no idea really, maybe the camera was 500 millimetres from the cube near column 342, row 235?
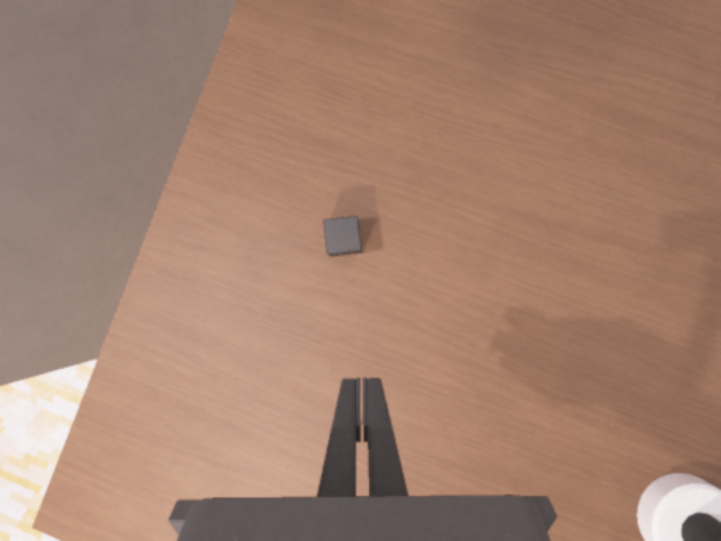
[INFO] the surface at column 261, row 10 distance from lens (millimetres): 362
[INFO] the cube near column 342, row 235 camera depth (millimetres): 313
